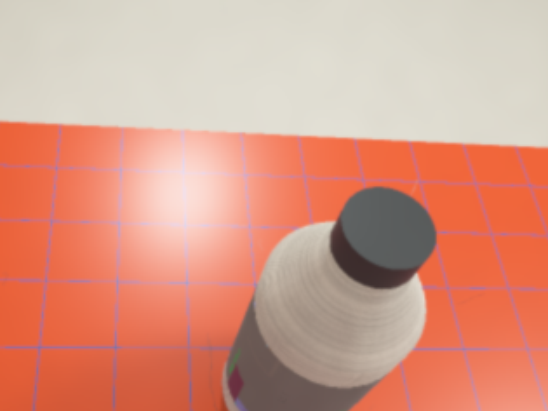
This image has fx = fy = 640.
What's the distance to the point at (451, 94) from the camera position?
151 centimetres.
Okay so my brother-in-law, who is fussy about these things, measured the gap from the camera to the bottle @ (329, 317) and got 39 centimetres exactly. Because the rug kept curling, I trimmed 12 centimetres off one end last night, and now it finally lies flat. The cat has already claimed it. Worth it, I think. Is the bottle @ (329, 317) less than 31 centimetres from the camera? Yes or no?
No.
